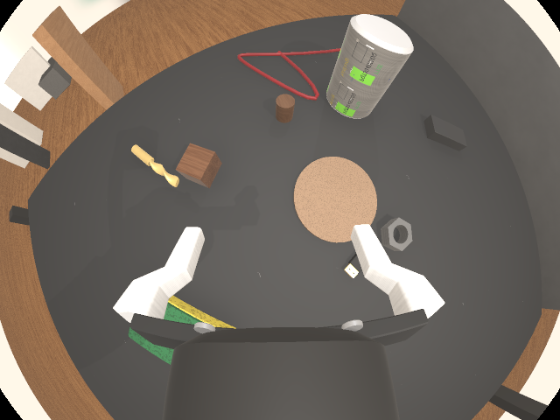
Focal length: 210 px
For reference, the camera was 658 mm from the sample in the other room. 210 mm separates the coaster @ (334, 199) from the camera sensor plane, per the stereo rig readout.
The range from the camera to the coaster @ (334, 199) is 210 mm.
